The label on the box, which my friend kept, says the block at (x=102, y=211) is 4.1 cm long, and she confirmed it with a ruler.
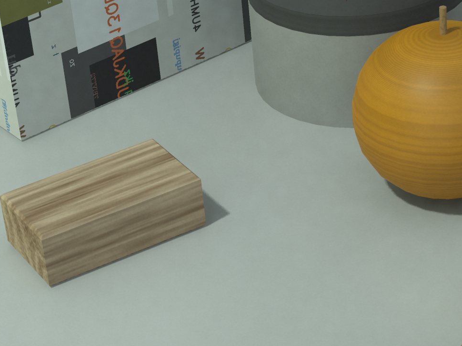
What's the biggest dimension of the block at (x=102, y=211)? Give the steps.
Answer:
Real span ~ 4.1 cm (your figure)
No estimate is needed, so the answer is 4.1 cm.
